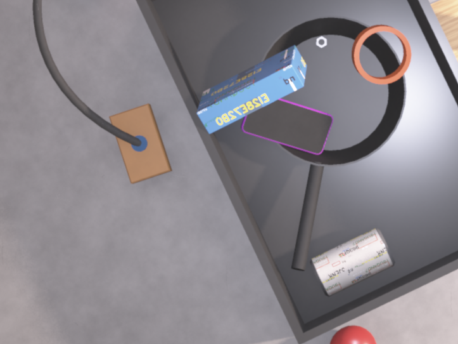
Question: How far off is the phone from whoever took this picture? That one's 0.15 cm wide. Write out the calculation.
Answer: 0.15 cm can't be right, so I'll go by the picture.
Actual size ≈ 6.7 cm
Endpoints: (280, 143), (293, 103)
Size in pixels = √((293 − 280)² + (143 − 103)²) = 42 px
Focal length ≈ 1660 px
Depth = focal length × actual size ÷ size in pixels = 1660 × 6.7 ÷ 42 = 264.8 cm
